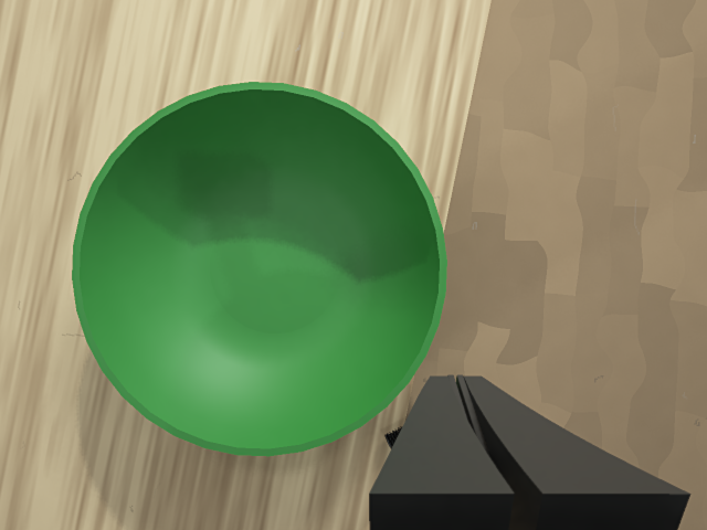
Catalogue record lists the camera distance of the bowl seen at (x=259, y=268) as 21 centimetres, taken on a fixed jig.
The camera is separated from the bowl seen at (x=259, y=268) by 21 centimetres.
